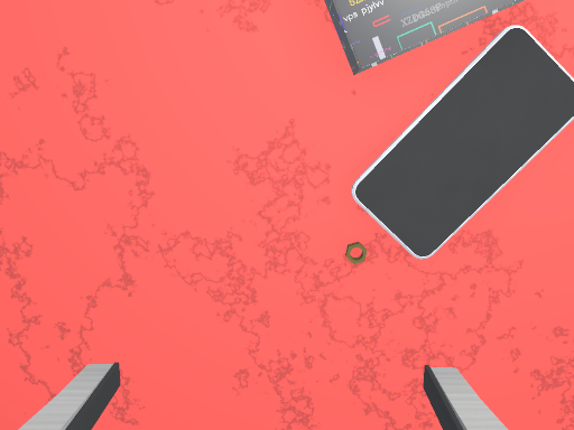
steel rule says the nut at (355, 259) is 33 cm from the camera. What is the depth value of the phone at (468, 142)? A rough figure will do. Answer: about 31 cm
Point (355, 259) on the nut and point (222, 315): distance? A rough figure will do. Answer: about 10 cm
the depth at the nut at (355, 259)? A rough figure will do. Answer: 33 cm
